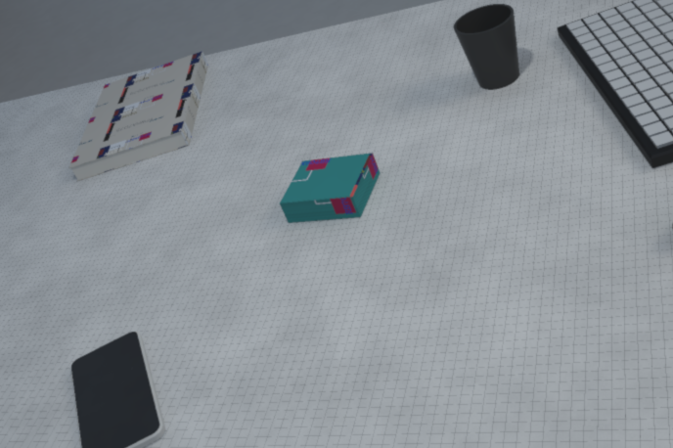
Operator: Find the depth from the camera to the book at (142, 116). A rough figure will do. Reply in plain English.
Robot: The range from the camera to the book at (142, 116) is 1.24 m.
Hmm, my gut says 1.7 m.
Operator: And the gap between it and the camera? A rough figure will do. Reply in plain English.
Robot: The z-distance from the camera to the book at (142, 116) is 1.24 m.
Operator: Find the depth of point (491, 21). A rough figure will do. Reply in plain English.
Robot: The camera depth at point (491, 21) is 1.02 m.
